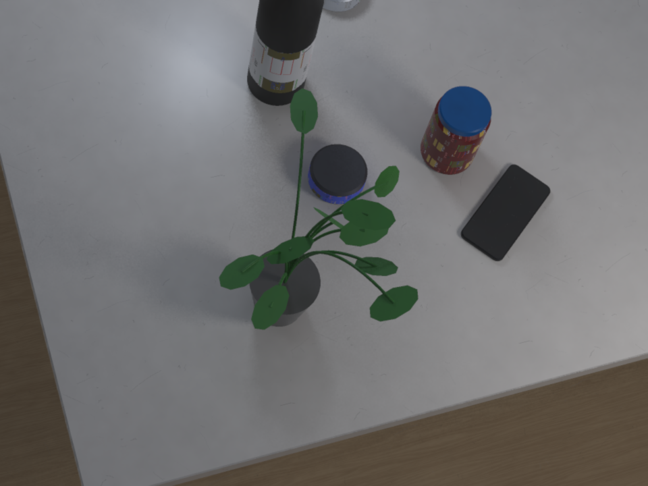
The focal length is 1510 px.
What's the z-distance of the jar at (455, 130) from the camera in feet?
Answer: 7 ft
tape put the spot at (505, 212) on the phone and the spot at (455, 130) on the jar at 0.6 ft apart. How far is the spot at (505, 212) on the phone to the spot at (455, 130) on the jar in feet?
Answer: 0.6 ft
